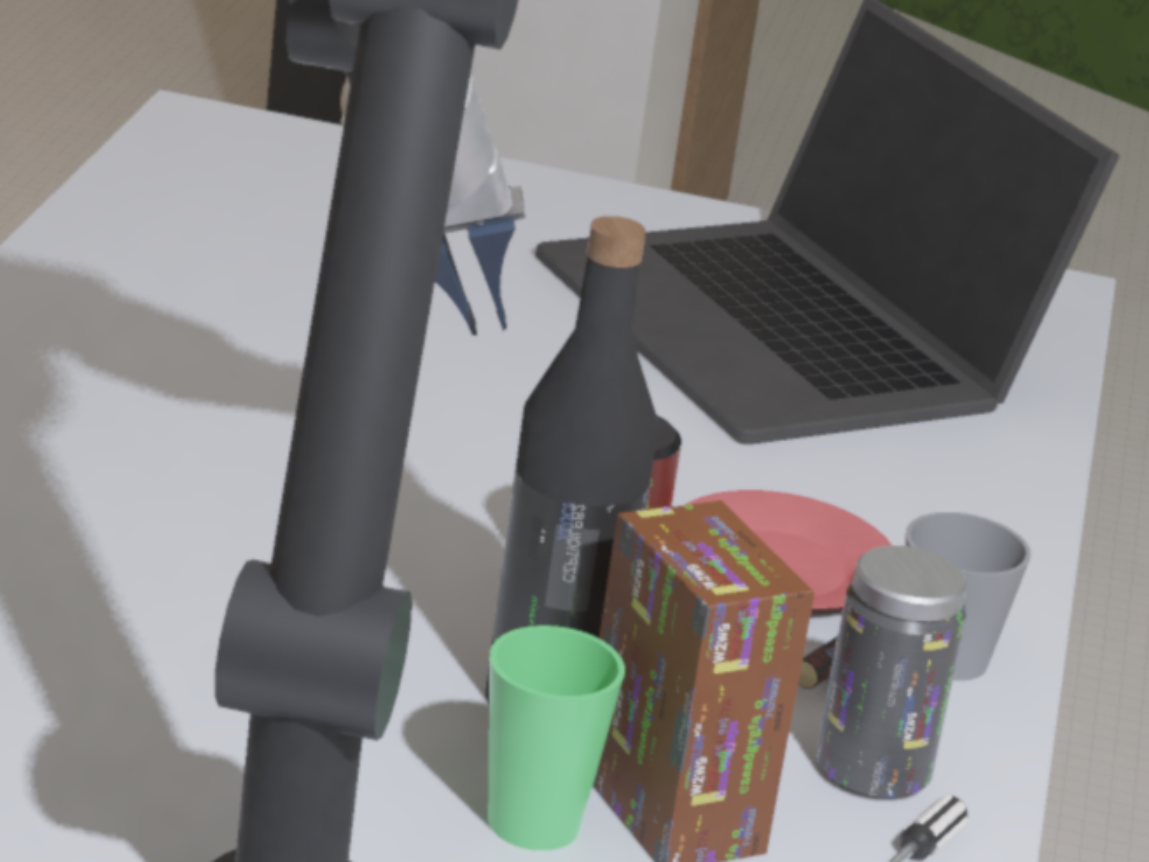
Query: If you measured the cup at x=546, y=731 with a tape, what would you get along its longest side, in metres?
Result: 0.12
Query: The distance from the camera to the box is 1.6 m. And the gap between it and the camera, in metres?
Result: 1.6
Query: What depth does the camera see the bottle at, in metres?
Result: 1.69
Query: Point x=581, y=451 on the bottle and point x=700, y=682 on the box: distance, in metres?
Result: 0.16
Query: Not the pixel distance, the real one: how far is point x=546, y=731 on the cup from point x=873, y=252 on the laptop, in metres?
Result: 0.83
